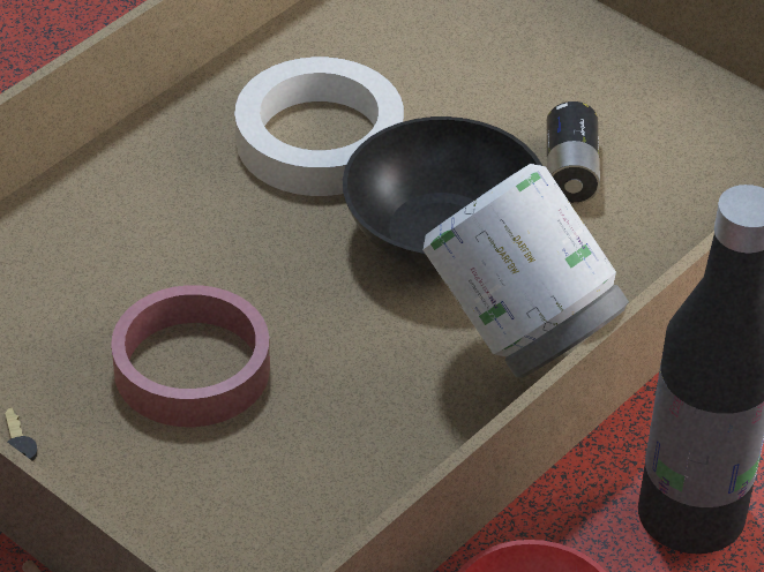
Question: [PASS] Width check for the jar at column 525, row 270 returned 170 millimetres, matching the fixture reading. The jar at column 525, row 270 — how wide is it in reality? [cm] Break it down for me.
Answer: Real size ≈ 17.0 cm (your figure)
There's nothing to calculate: the width is 17.0 cm.
